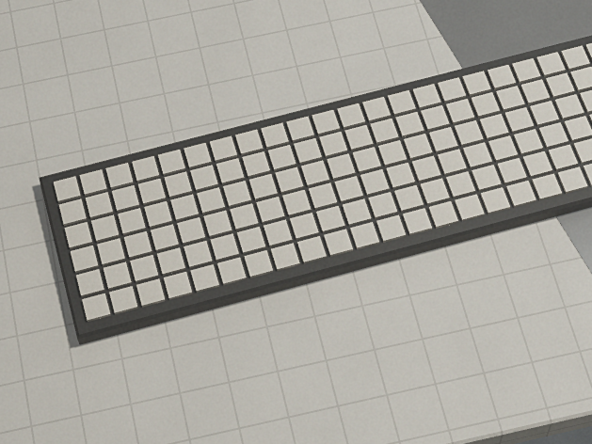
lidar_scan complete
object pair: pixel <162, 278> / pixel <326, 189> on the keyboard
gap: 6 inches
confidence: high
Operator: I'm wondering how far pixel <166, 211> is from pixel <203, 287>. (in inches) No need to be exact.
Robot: 3 inches
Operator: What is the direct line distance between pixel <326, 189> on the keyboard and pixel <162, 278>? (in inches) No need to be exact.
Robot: 6 inches
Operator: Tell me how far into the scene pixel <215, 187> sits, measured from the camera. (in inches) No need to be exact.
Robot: 50 inches
